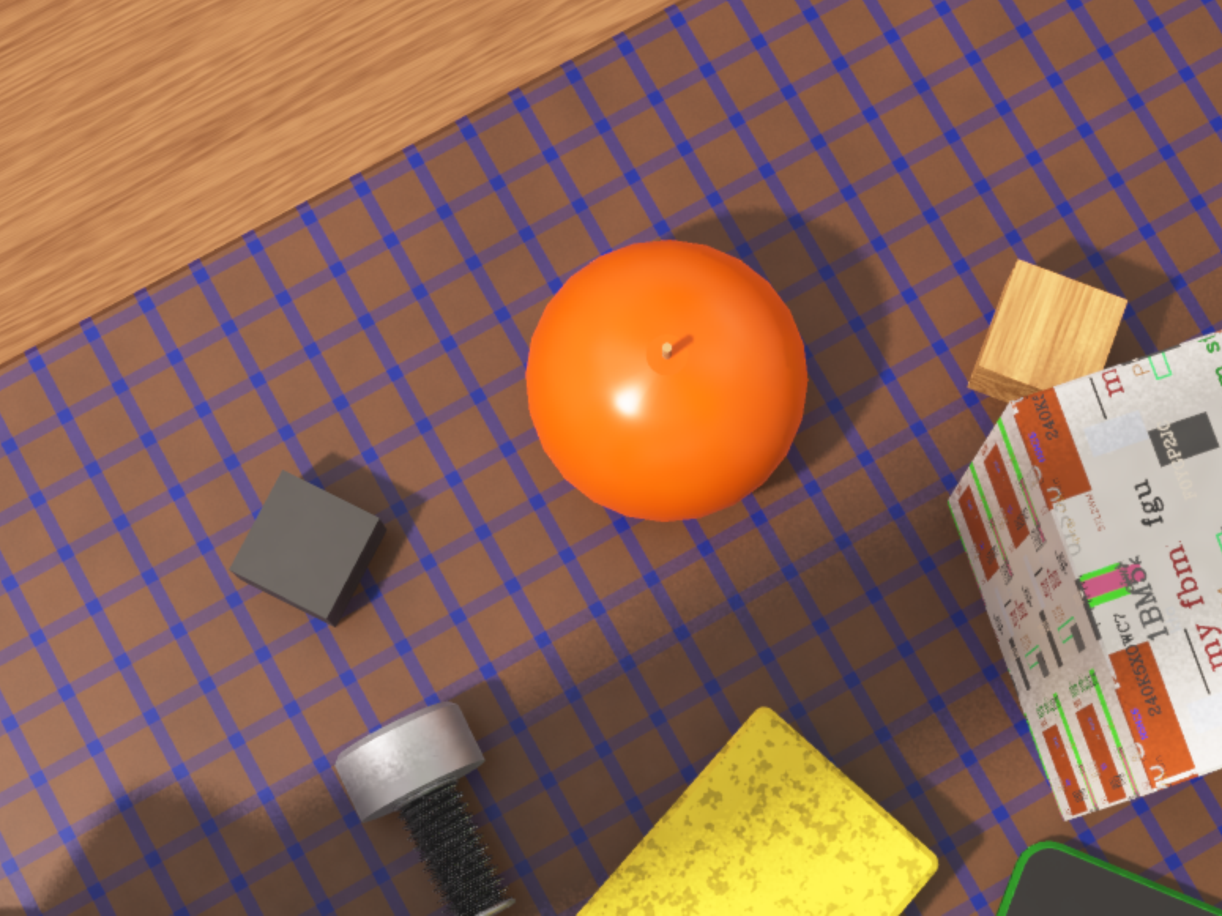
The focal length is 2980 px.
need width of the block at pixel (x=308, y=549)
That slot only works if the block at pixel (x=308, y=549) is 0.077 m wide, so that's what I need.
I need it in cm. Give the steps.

Depth ~ 84.1 cm
Opposite edges: (255, 521), (362, 576)
Size in the image = sqrt((362 - 255)**2 + (576 - 521)**2) = 120 px
Real size = depth * size in the image / focal length = 84.1 * 120 / 2980 = 3.4 cm
